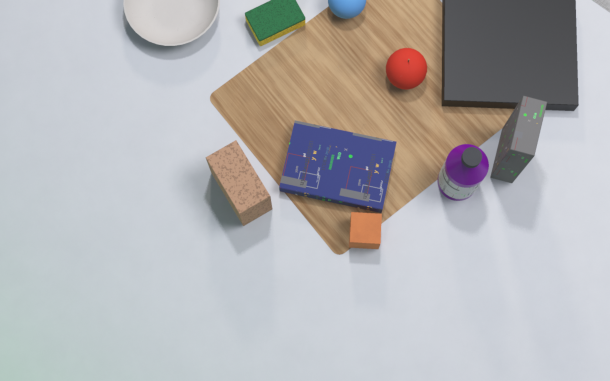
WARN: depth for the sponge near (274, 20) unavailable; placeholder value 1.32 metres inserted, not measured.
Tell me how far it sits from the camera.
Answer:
around 1.68 metres
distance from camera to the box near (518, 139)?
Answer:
around 1.48 metres
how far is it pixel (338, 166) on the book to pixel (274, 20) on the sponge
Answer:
around 0.28 metres
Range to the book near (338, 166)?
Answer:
around 1.63 metres
